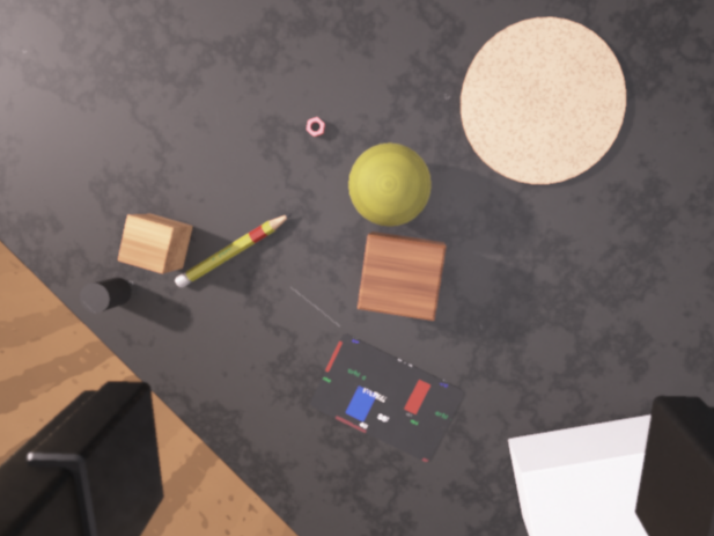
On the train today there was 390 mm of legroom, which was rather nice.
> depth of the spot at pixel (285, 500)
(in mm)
approximately 366 mm
